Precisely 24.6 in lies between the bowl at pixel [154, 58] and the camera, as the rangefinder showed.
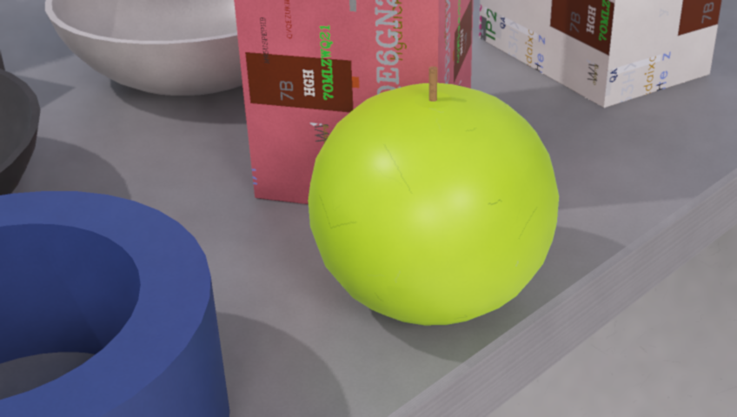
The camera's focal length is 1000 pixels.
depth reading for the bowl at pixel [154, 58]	24.6 in
